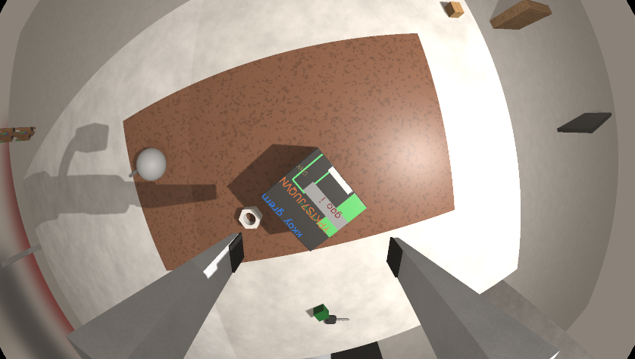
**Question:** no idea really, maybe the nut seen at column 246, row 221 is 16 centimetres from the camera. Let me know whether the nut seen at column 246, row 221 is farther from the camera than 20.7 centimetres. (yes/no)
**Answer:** yes

